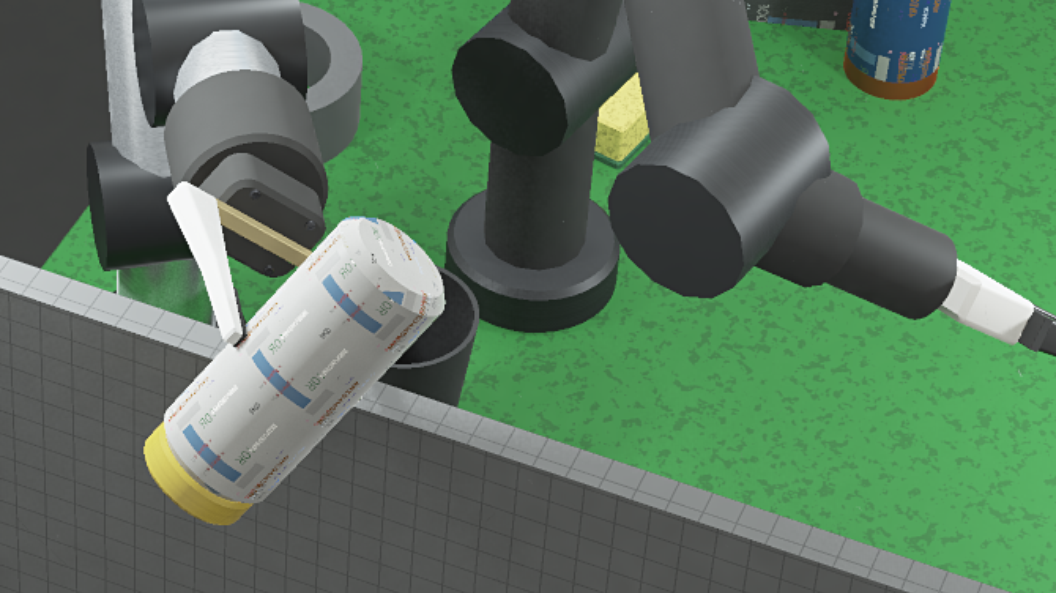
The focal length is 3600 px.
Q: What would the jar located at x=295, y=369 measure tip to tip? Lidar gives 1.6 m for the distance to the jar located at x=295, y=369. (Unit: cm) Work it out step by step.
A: Depth = 160.0 cm (as stated)
Endpoints: (171, 499), (414, 243)
Apparent size = √((414 - 171)² + (499 - 243)²) = 353 px
Actual size = depth · apparent size / focal length = 160.0 · 353 / 3600 = 15.7 cm
